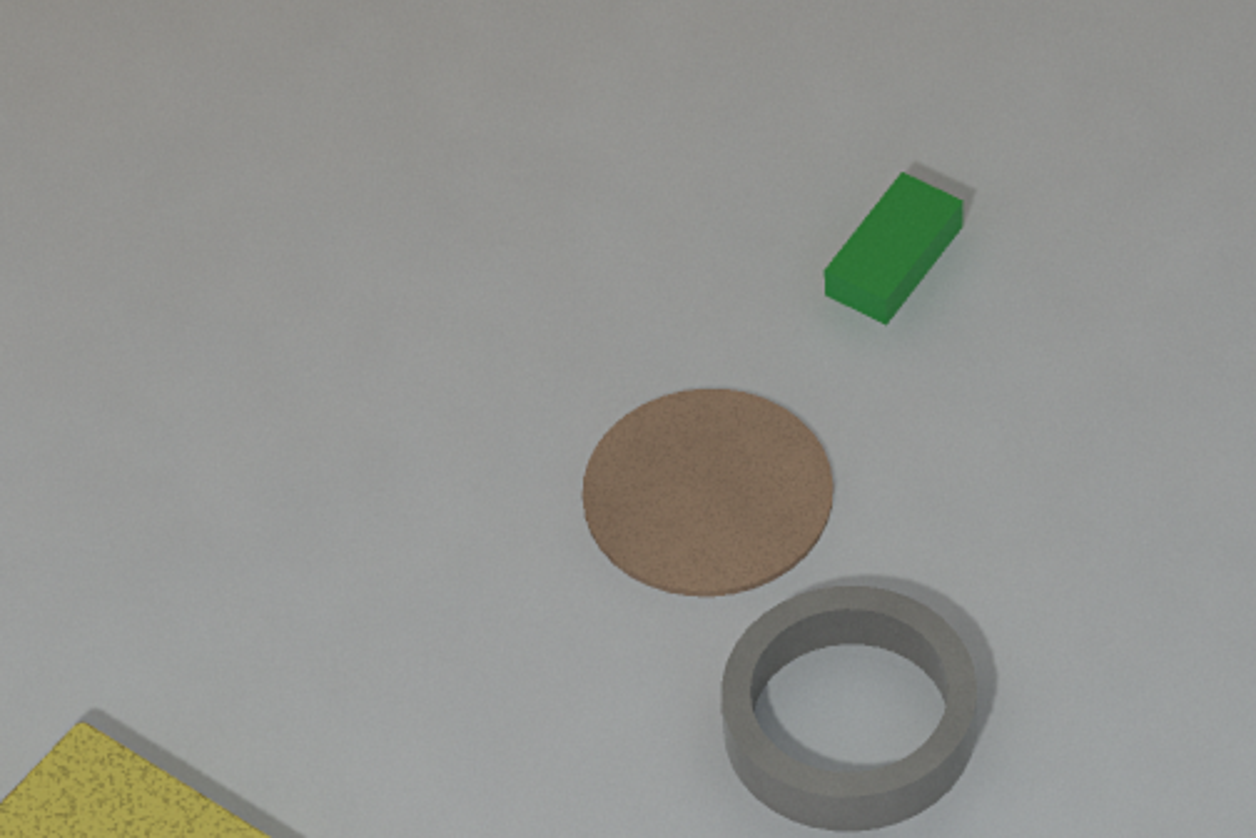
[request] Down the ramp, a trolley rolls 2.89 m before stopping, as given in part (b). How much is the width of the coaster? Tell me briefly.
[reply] Edge to edge, the coaster spans 0.1 m.
